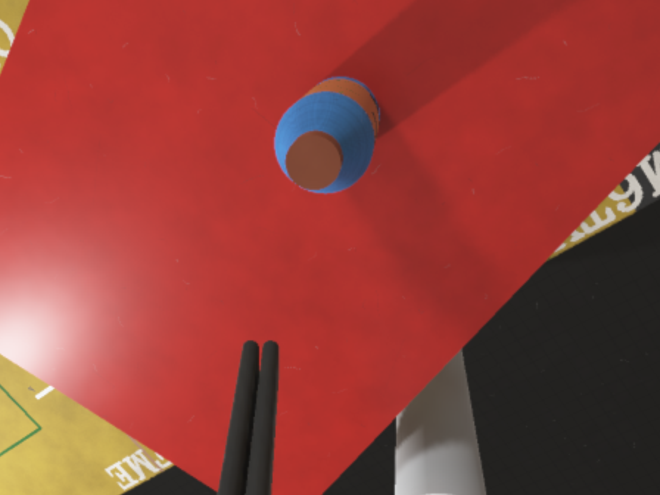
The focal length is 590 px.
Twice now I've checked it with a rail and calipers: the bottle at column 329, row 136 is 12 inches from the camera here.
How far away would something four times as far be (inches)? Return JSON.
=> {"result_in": 48}
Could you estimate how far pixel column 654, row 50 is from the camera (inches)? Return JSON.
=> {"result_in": 15.6}
